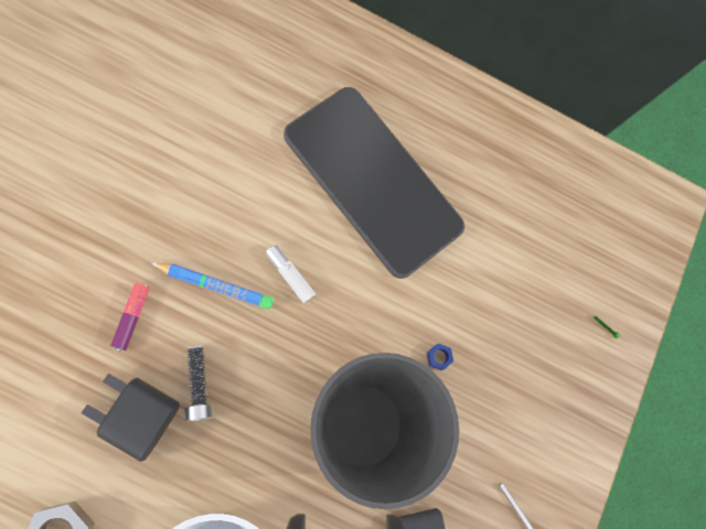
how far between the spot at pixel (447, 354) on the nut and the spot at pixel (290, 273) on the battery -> 0.122m
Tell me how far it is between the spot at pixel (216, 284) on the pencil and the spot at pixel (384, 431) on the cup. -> 0.149m
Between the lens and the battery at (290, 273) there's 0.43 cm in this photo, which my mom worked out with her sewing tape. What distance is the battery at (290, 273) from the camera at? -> That 0.43 cm doesn't fit this picture. I'd estimate 0.435m.
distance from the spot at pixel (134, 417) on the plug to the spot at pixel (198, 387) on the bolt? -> 0.042m
